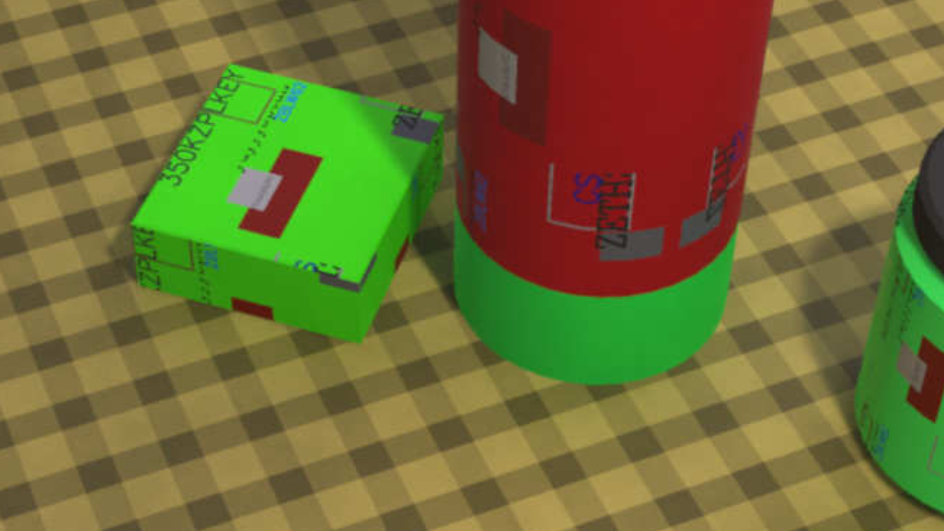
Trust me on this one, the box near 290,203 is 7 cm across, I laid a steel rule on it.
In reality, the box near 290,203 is 7 cm wide.
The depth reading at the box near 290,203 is 58 cm.
